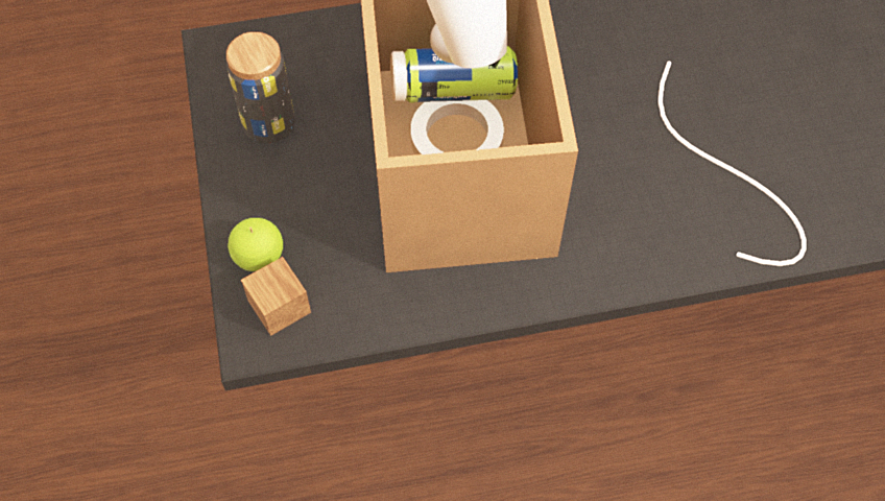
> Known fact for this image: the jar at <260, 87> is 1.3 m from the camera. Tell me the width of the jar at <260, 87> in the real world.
0.06 m wide.
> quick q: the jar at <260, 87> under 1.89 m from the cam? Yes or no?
yes
